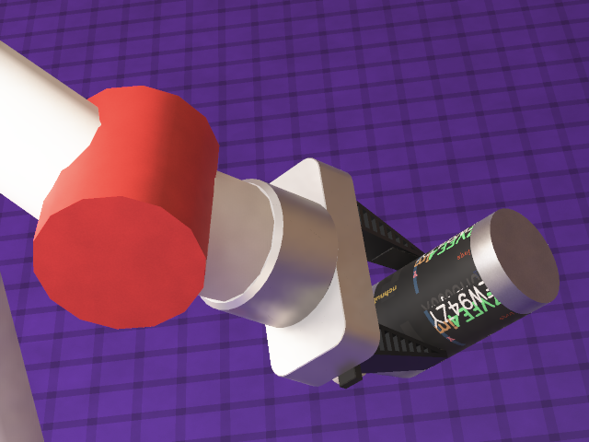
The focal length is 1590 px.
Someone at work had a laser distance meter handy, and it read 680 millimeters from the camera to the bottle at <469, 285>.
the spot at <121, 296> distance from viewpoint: 595 millimeters.
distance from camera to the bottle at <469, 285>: 680 millimeters.
